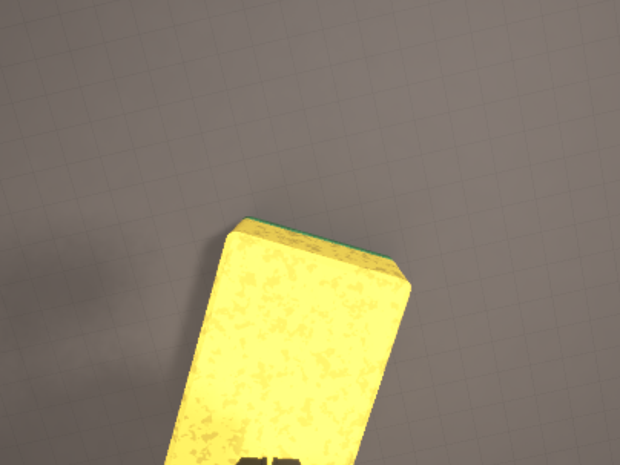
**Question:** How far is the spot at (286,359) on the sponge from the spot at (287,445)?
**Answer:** 2.9cm

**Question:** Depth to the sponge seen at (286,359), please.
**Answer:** 16.1cm

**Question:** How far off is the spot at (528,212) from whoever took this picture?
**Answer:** 19.1cm

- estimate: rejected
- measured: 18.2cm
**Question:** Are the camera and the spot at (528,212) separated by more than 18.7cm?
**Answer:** no

